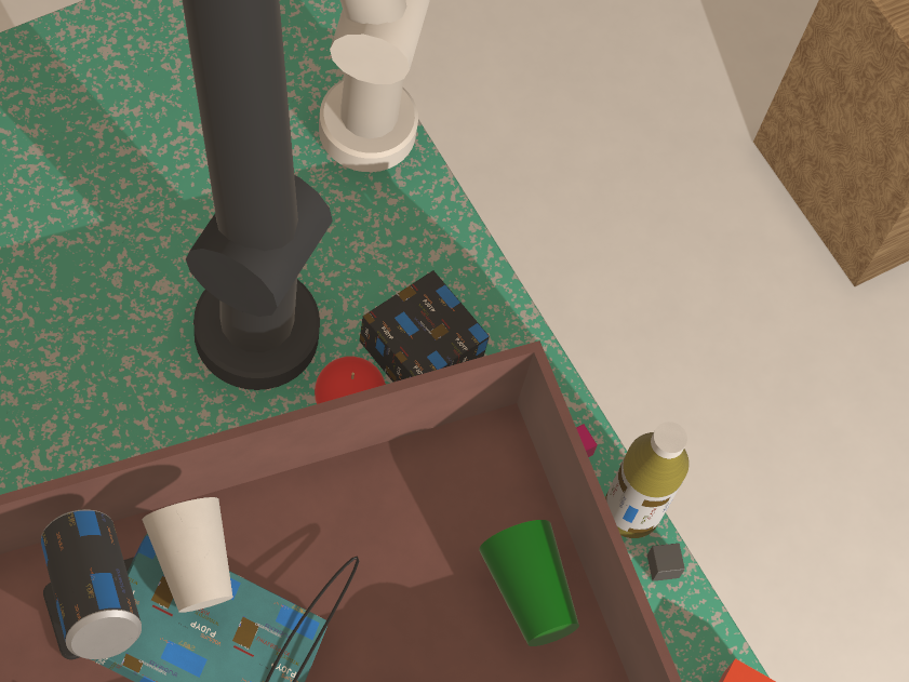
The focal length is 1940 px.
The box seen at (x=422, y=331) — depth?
1.88 metres.
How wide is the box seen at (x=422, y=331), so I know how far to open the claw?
0.1 metres.
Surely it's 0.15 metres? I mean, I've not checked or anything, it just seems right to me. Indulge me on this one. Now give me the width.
0.1 metres.
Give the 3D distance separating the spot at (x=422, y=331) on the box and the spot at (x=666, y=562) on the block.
0.32 metres.
